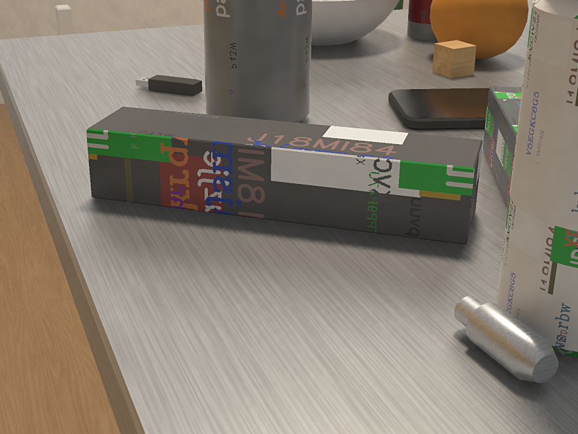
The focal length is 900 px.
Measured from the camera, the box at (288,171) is 0.454 meters away.
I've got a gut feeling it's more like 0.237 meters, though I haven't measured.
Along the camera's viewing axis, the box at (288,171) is 0.454 meters out.
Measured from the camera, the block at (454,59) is 0.731 meters away.
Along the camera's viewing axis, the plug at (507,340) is 0.334 meters out.
